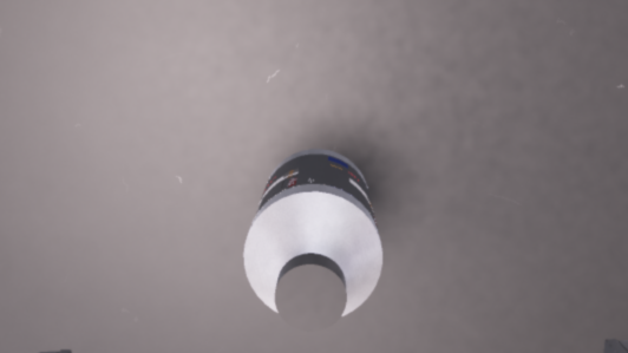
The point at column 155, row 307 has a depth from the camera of 42 centimeters.
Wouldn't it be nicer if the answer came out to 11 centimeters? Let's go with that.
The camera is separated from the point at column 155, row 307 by 42 centimeters.
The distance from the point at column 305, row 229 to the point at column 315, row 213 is 1 centimeter.
